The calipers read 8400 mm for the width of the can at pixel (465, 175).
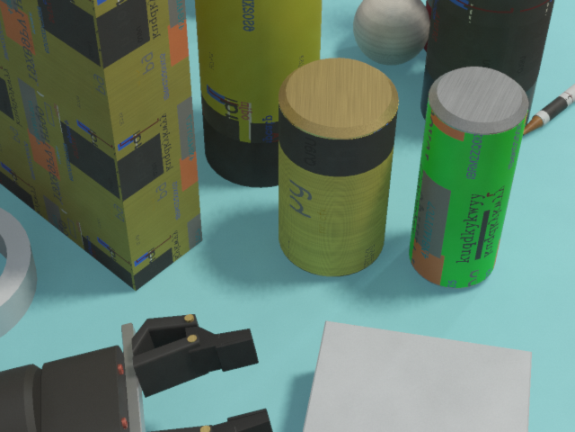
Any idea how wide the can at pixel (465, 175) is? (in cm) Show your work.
8400 mm can't be right, so I'll go by the picture.
Depth ~ 62.9 cm
Edges: (418, 171), (511, 184)
Apparent size = sqrt((511 - 418)**2 + (184 - 171)**2) = 94 px
Focal length ~ 1130 px
Real size = depth * apparent size / focal length = 62.9 * 94 / 1130 = 5.2 cm
